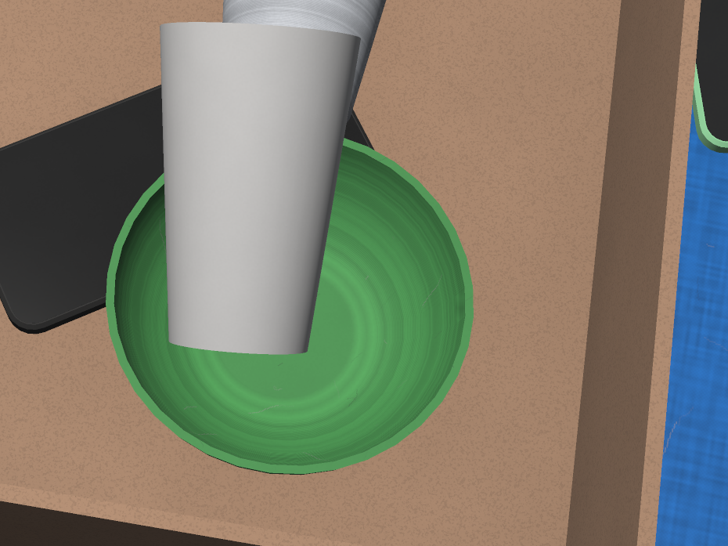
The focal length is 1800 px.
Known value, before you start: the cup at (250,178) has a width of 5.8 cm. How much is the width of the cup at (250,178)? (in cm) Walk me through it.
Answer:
Actual span = 5.8 cm (your figure)
No estimate is needed, so the answer is 5.8 cm.
